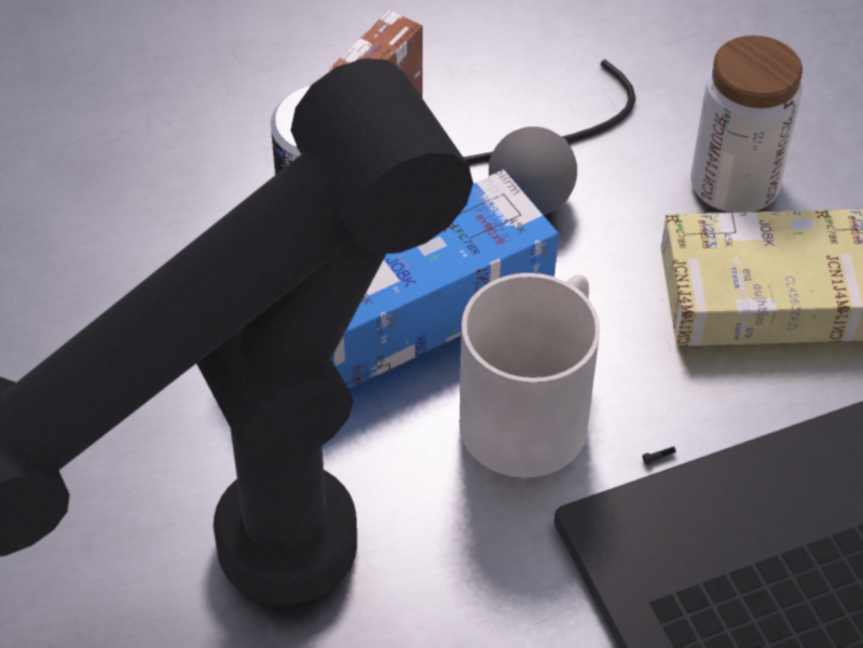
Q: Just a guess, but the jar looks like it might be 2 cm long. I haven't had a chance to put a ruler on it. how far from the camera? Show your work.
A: Real span ≈ 13.4 cm
Edge pixels: (729, 210), (763, 37)
Span in the image = sqrt((763 - 729)^2 + (210 - 37)^2) = 176 px
Focal length ≈ 1850 px
Distance from the camera = focal length * real span / span in the image = 1850 * 13.4 / 176 = 140.9 cm
